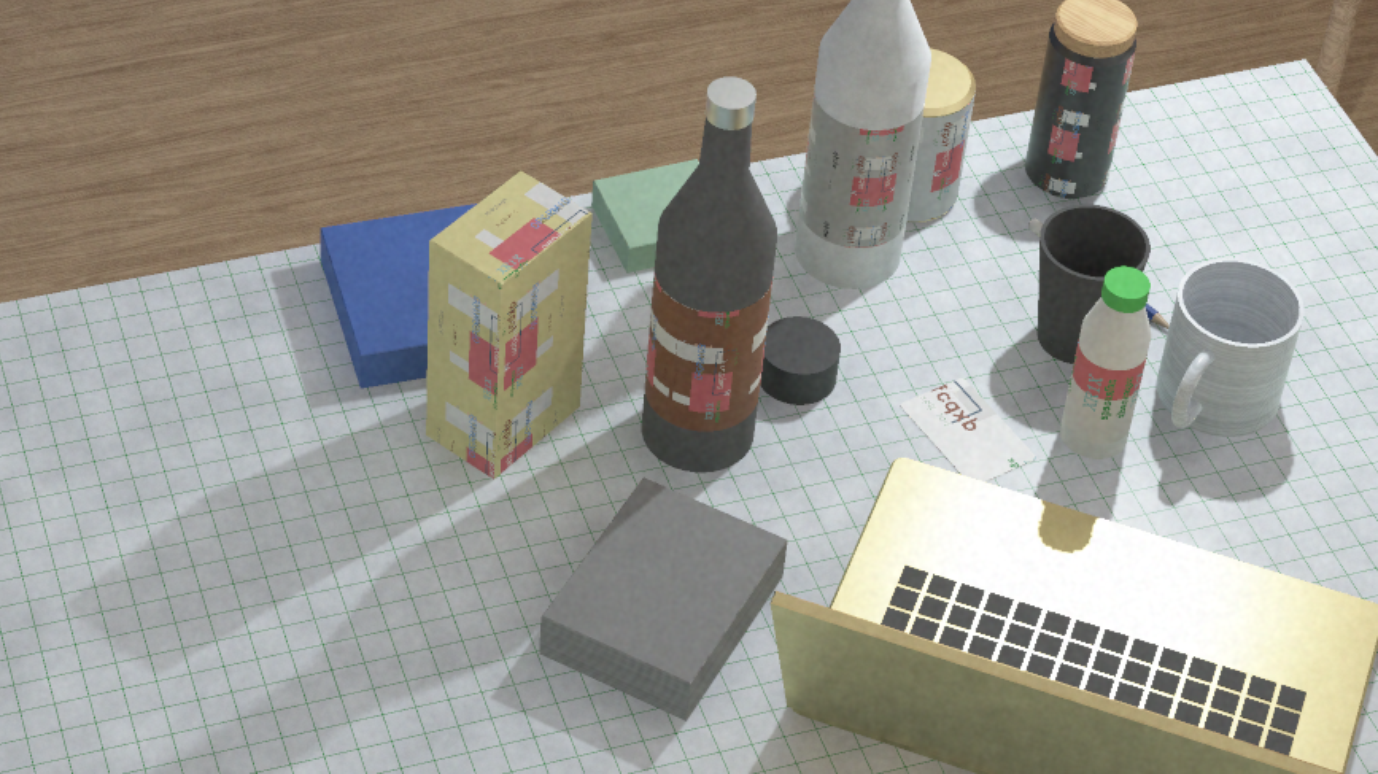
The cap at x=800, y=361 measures 0.05 m across.
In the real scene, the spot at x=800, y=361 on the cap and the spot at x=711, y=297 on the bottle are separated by 0.17 m, point to point.
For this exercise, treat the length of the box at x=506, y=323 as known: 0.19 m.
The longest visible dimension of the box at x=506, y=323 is 0.19 m.
